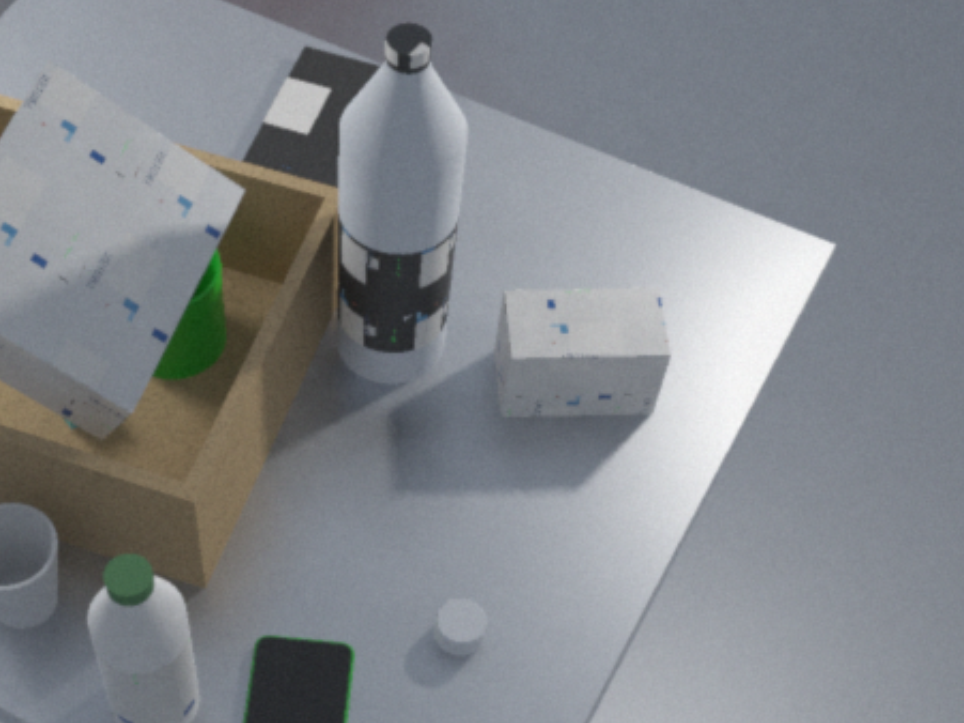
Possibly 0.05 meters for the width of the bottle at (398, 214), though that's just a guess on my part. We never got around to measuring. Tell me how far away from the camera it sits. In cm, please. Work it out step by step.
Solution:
Actual size ≈ 8.4 cm
Edges: (338, 201), (458, 204)
Apparent size = sqrt((458 - 338)^2 + (204 - 201)^2) = 120 px
Focal length ≈ 1560 px
Distance = focal length * actual size / apparent size = 1560 * 8.4 / 120 = 109.2 cm
